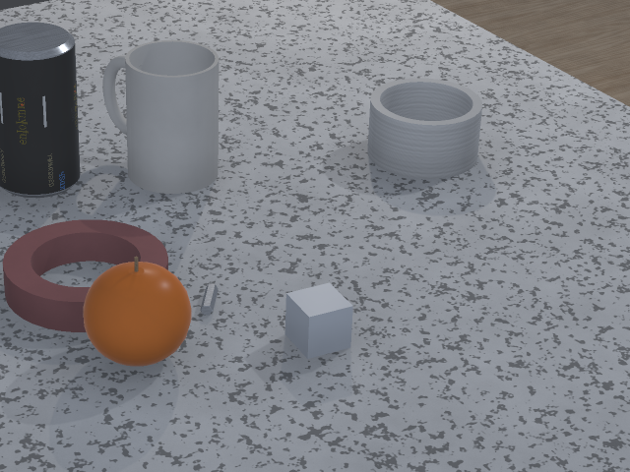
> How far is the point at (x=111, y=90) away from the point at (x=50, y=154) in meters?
0.095 m
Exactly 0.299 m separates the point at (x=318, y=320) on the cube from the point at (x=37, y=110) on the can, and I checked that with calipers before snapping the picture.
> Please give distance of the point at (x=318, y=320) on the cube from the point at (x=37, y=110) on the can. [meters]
0.299 m
